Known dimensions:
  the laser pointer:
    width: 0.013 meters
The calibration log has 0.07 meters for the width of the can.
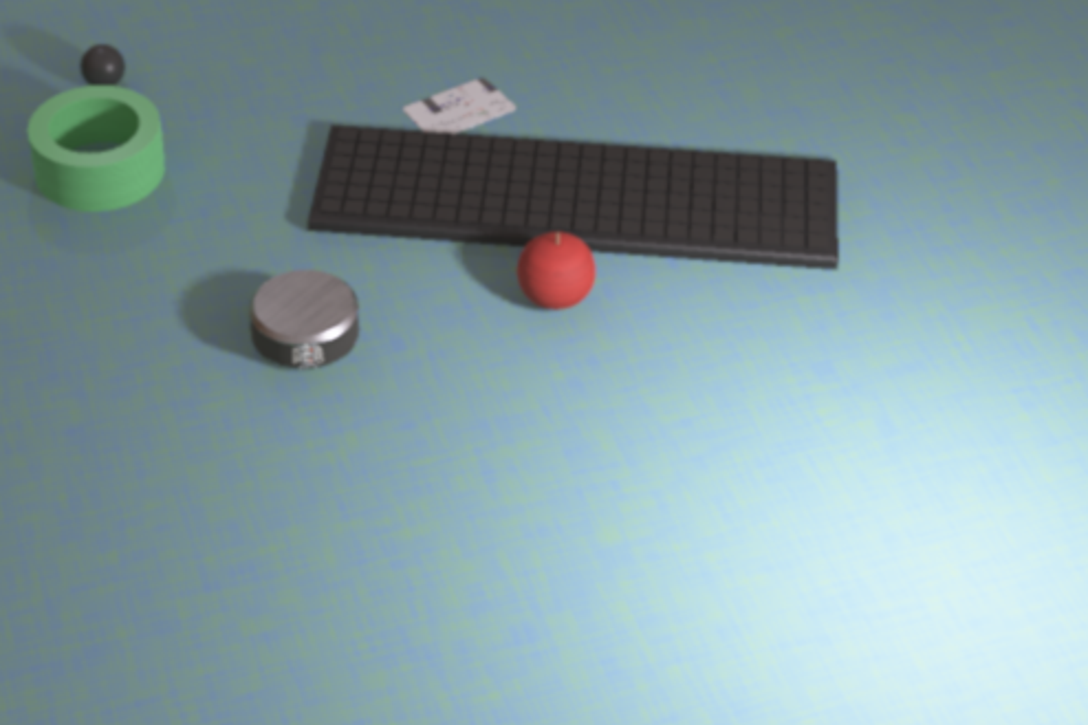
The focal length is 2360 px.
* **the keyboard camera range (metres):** 1.65
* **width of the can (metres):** 0.07
